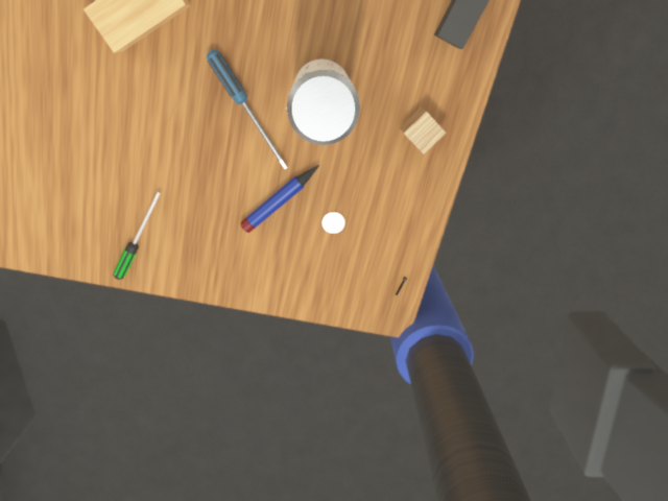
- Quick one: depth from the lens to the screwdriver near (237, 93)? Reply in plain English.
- The distance from the camera to the screwdriver near (237, 93) is 47.8 cm.
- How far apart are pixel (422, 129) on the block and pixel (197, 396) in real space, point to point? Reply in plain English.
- The 3D distance between pixel (422, 129) on the block and pixel (197, 396) comes to 141 cm.
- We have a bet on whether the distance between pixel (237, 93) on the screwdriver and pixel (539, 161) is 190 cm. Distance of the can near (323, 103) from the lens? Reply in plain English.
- The can near (323, 103) sits 36.7 cm from the camera.
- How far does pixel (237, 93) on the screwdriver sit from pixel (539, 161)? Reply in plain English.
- A straight line from pixel (237, 93) on the screwdriver to pixel (539, 161) would be 110.7 cm long.
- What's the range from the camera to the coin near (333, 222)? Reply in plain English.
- The distance between the lens and the coin near (333, 222) is 54.5 cm.
